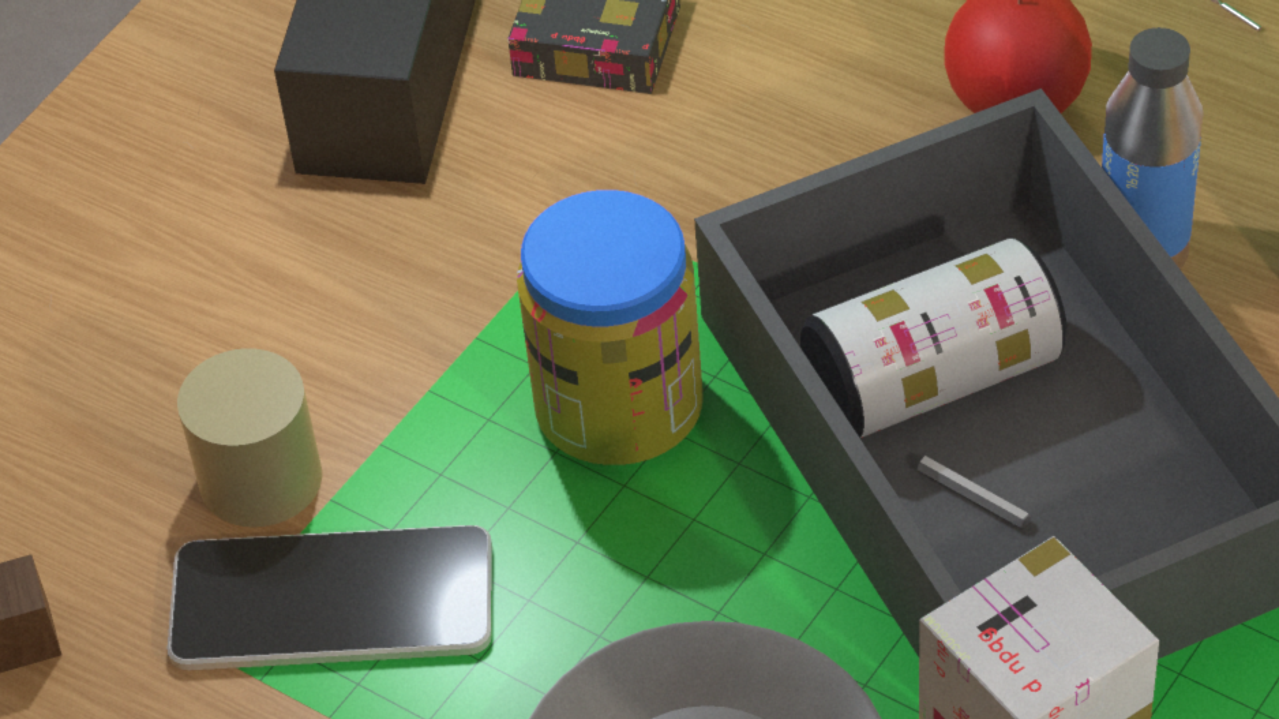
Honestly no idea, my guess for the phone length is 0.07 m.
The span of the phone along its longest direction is 0.16 m.
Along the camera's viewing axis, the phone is 1.6 m out.
